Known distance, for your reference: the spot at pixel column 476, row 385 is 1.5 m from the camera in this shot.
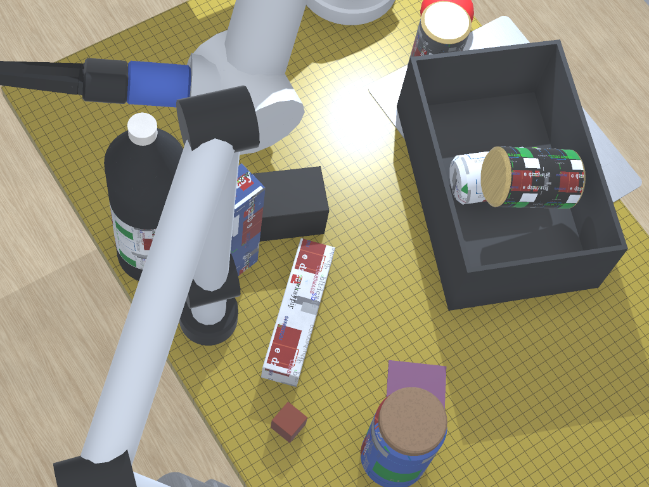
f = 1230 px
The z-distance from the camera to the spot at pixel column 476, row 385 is 1.5 m.
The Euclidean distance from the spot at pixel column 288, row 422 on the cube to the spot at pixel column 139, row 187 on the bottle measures 0.33 m.
